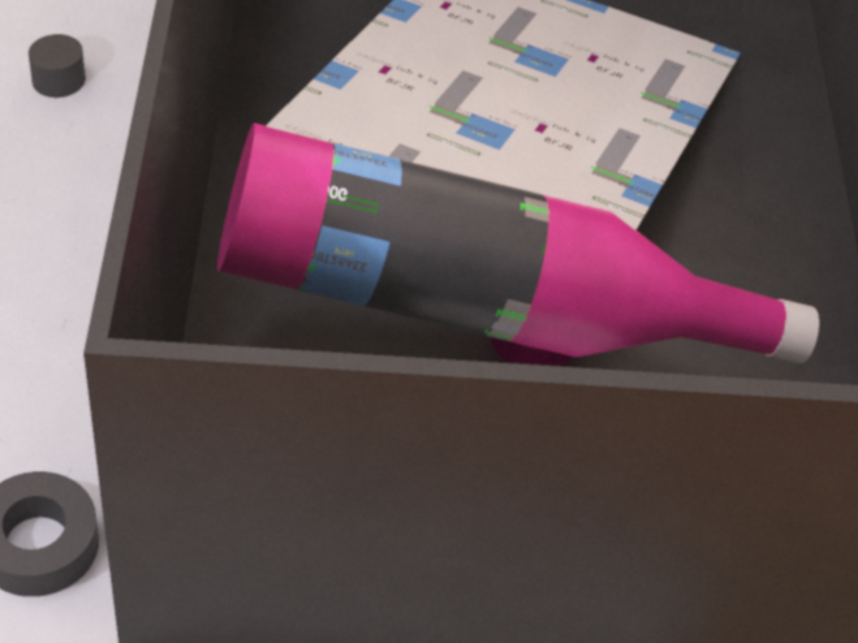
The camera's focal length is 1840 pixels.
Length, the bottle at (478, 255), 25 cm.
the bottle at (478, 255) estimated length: 25 cm
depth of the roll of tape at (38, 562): 73.8 cm
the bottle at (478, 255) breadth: 6 cm
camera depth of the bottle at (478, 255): 72.5 cm
